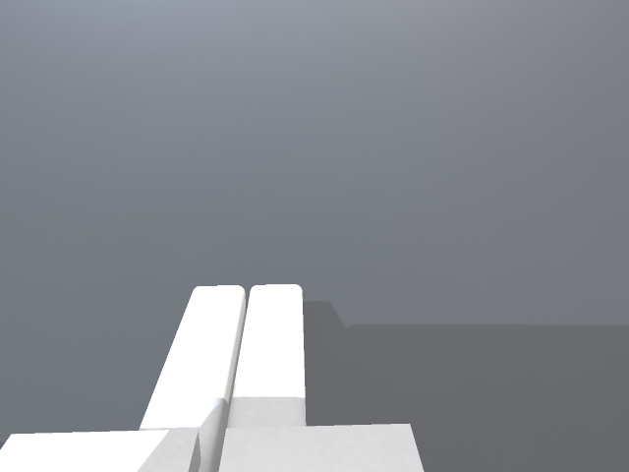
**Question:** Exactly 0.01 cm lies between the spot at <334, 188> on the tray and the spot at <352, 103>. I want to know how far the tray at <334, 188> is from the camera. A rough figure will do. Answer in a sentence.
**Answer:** Its depth is about 13 cm.

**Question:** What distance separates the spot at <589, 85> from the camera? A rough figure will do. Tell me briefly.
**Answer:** Maybe 12 cm.

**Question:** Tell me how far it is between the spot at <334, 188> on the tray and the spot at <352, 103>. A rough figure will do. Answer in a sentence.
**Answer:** About 2 cm, going by the photo. Is 0.01 cm a typo?

